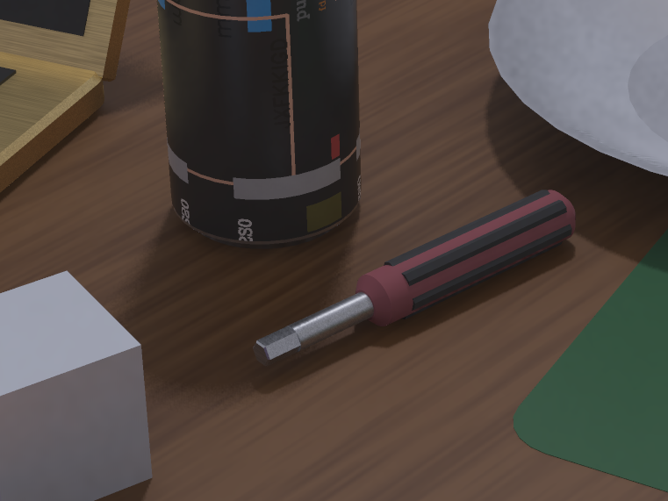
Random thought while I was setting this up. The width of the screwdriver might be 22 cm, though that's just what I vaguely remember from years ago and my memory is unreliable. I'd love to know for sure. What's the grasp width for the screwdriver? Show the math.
Depth ≈ 58.3 cm
Edge pixels: (401, 255), (427, 308)
Size in the image = √((427 − 401)² + (308 − 255)²) = 59 px
Focal length ≈ 2270 px
Real size = depth × size in the image / focal length = 58.3 × 59 / 2270 = 1.5 cm
